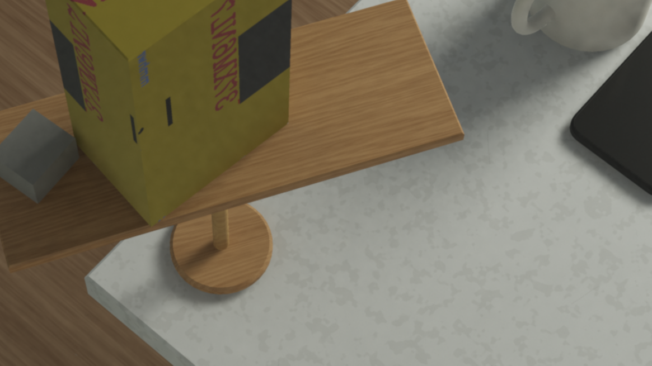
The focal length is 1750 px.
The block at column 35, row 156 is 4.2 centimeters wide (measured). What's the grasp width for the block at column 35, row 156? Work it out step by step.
Real size ≈ 4.2 cm (from the question)
So the width is 4.2 cm.
